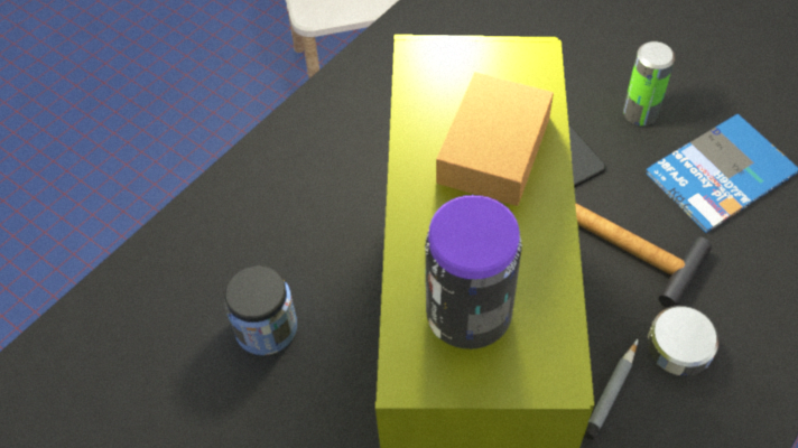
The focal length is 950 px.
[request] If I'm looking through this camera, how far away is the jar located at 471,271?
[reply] 720 mm
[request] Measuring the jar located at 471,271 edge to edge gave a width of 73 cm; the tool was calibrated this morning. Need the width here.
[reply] 73 cm can't be right. It looks like about 73 mm.
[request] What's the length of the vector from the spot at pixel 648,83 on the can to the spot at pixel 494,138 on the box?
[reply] 507 mm
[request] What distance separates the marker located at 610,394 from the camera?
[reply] 1162 mm
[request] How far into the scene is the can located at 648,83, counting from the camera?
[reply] 1357 mm
